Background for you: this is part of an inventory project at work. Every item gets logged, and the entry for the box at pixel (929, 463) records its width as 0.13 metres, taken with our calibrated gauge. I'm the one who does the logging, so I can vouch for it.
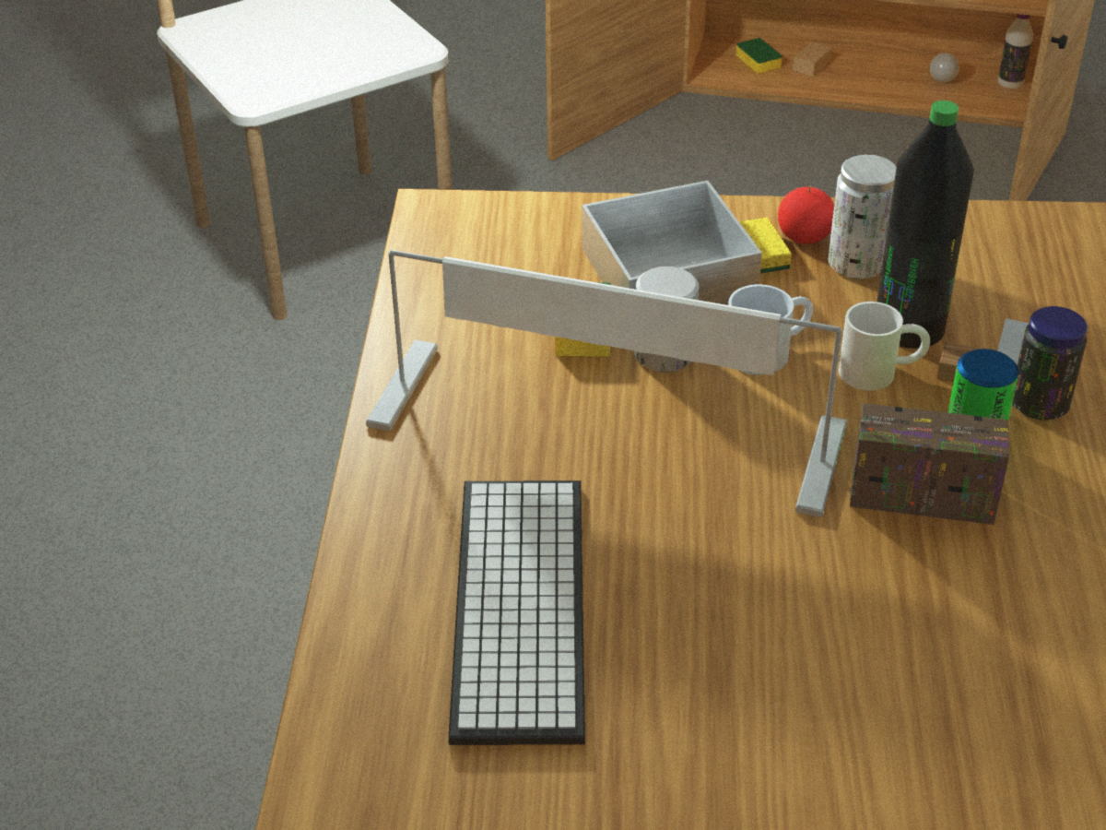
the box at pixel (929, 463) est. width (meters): 0.13
